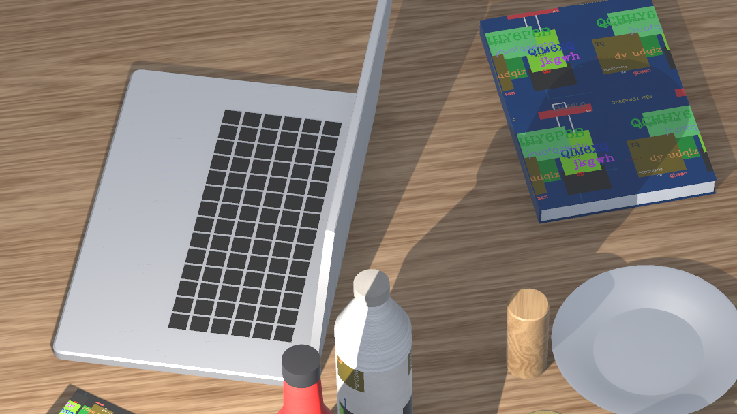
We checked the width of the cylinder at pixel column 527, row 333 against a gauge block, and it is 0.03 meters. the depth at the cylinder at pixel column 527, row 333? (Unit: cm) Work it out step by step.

Actual size: about 3.0 cm (from the question)
Opposite edges: (507, 332), (548, 333)
Apparent size = sqrt((548 - 507)^2 + (333 - 332)^2) = 41 px
Focal length: about 3260 px
Distance from the camera = focal length * actual size / apparent size = 3260 * 3.0 / 41 = 238.5 cm
